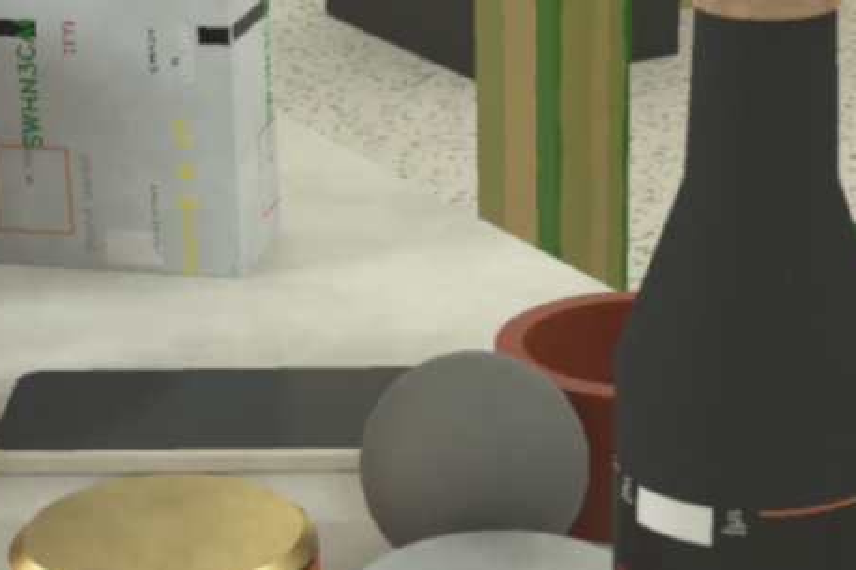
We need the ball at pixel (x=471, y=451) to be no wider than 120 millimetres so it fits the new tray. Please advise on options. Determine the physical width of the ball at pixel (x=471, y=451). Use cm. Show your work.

Distance ≈ 76.2 cm
Edge pixels: (359, 455), (583, 437)
Size in pixels = √((583 - 359)² + (455 - 437)²) = 225 px
Focal length ≈ 2670 px
Real size = distance × size in pixels / focal length = 76.2 × 225 / 2670 = 6.4 cm
